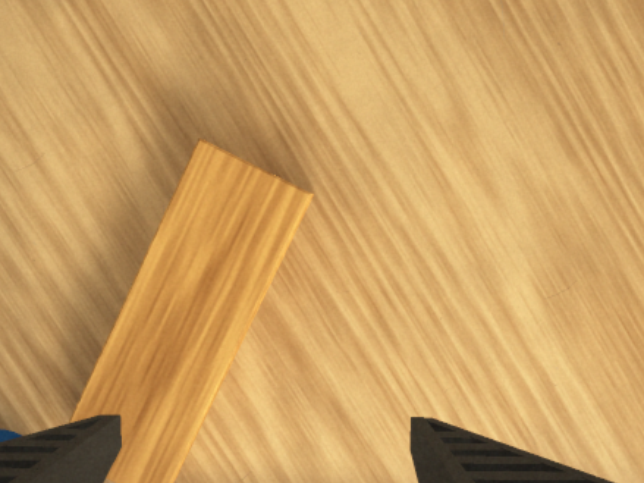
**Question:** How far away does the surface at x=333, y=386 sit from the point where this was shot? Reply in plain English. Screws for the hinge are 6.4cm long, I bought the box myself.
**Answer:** 26.6cm.

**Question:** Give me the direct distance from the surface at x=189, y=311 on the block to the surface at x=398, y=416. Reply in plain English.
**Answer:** They're about 10cm apart.

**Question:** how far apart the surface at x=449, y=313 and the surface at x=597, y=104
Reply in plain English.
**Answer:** ~10.3cm

